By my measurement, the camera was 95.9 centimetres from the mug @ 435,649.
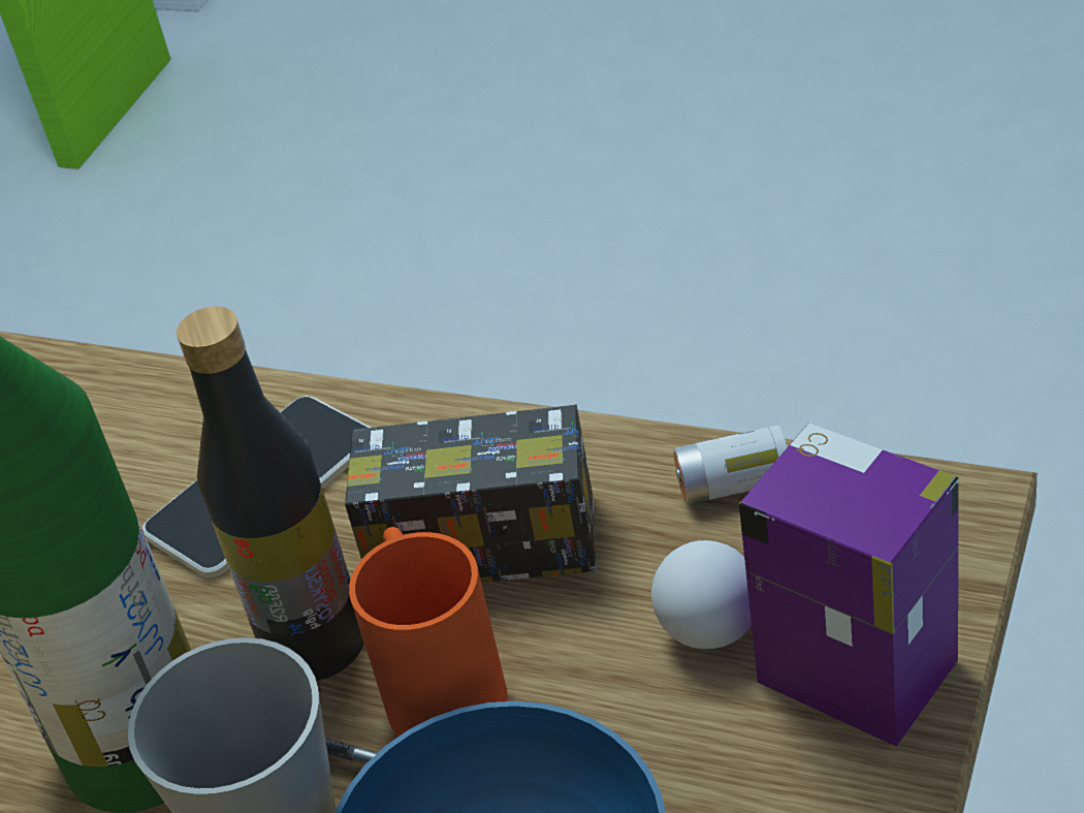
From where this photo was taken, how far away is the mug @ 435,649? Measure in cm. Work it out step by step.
Distance = 95.9 cm (from the question)
There's nothing to calculate: the depth is 95.9 cm.
